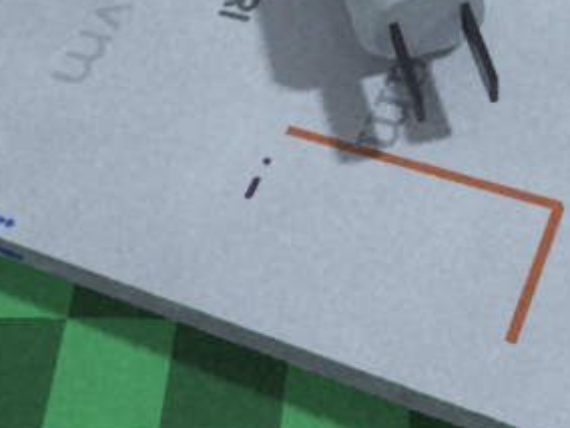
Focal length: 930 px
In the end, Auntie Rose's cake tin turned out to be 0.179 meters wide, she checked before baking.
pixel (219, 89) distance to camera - 0.18 meters
